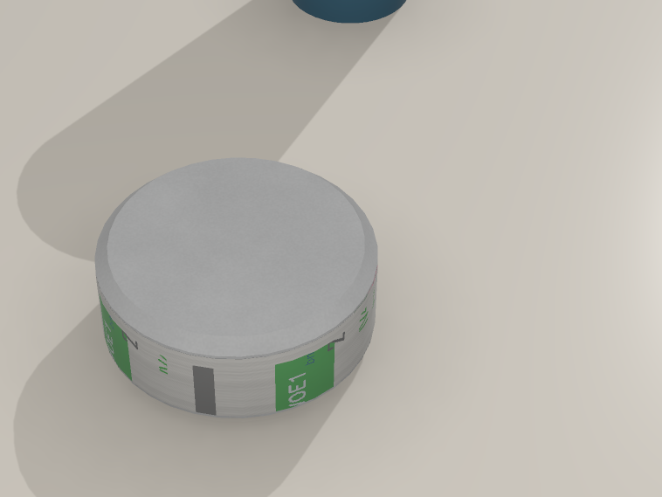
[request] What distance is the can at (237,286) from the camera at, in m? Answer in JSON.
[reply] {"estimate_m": 0.442}
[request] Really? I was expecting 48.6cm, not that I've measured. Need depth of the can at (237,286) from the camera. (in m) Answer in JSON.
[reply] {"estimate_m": 0.442}
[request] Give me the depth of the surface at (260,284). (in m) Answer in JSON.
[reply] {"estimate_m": 0.442}
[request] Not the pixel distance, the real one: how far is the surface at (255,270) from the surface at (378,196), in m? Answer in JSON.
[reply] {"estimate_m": 0.089}
